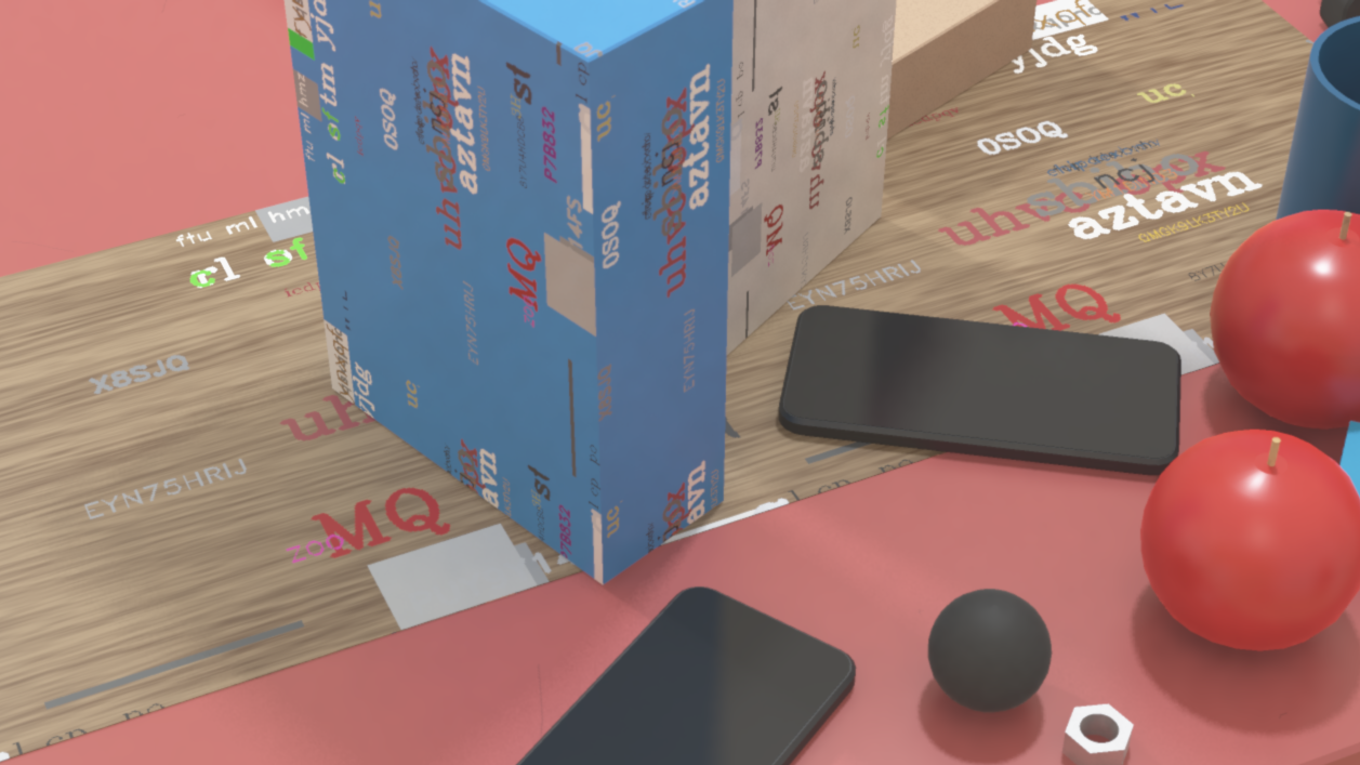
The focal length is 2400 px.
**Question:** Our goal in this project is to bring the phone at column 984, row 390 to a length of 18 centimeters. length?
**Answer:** 14.6 centimeters

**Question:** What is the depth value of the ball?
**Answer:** 75.5 centimeters

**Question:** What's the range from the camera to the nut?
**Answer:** 77.1 centimeters

